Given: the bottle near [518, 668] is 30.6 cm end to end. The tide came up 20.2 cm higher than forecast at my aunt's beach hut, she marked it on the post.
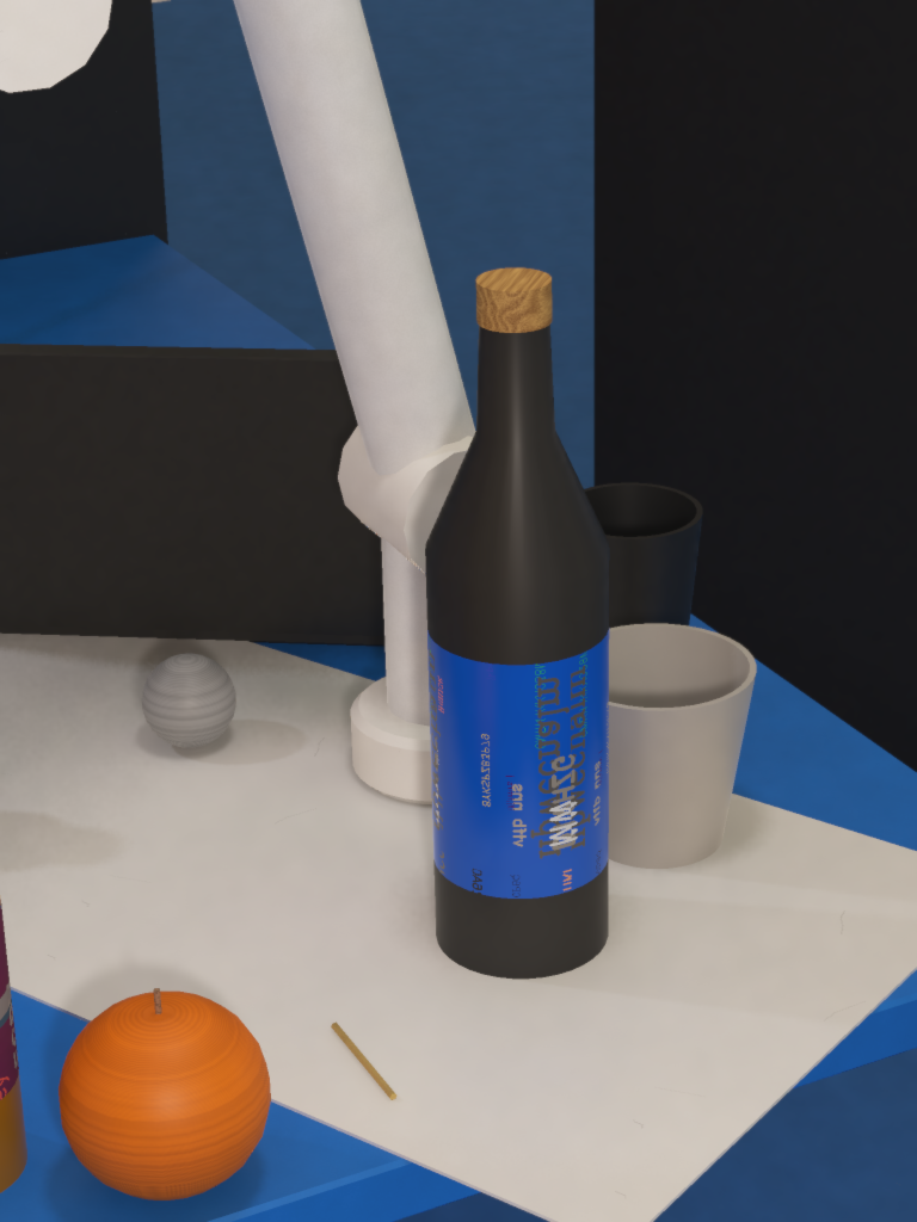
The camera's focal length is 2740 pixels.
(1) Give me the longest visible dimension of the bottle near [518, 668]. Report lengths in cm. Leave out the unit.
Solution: 30.6
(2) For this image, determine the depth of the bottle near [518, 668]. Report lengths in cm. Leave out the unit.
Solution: 111.3
